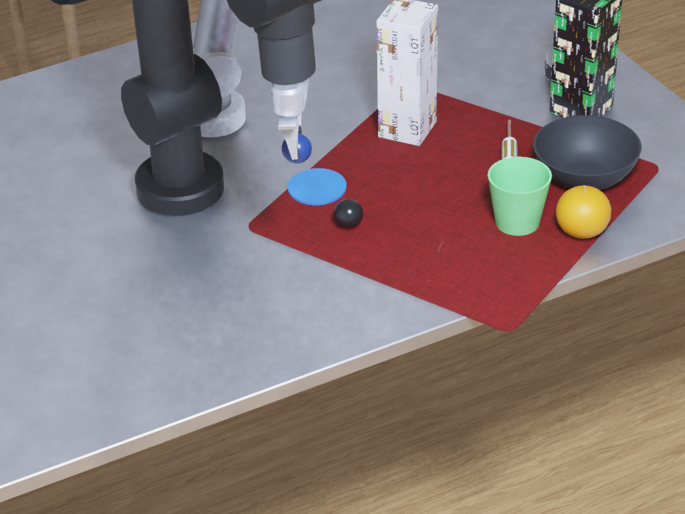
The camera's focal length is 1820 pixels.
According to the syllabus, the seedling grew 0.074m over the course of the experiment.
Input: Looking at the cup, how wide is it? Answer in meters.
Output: Roughly 0.08m.
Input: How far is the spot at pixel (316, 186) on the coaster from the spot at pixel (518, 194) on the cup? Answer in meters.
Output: Roughly 0.32m.
